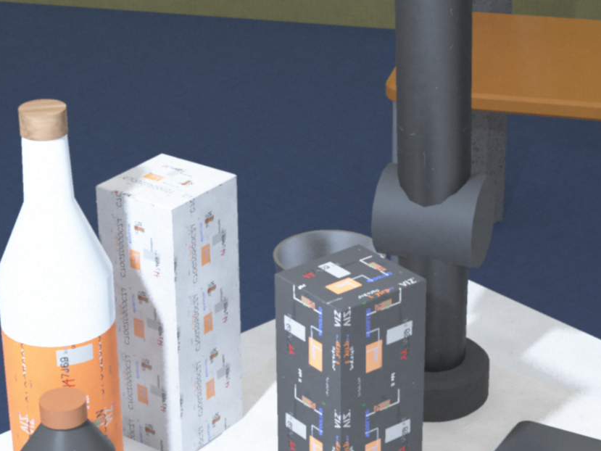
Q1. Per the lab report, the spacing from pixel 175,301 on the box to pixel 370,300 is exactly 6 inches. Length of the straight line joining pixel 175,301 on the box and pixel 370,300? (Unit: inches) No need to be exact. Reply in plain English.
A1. The 3D distance between pixel 175,301 on the box and pixel 370,300 comes to 6 inches.

